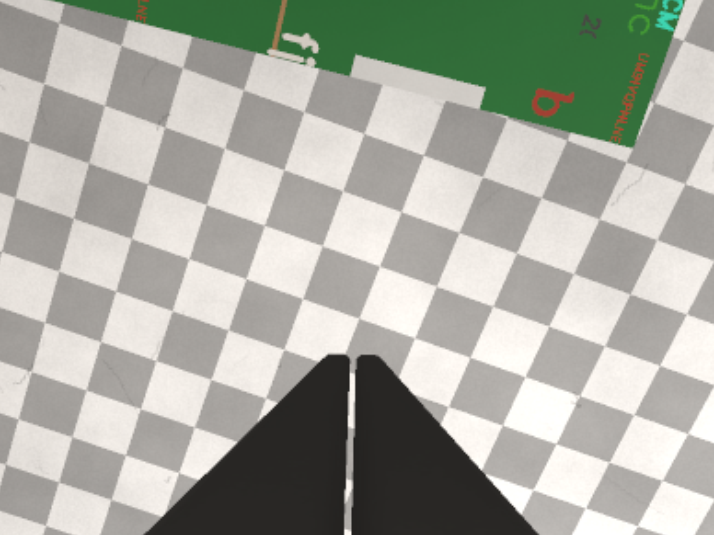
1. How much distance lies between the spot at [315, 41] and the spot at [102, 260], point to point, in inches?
about 3.7 in
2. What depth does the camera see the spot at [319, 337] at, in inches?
about 10.7 in
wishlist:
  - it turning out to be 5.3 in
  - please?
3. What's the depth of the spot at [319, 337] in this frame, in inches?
about 10.7 in
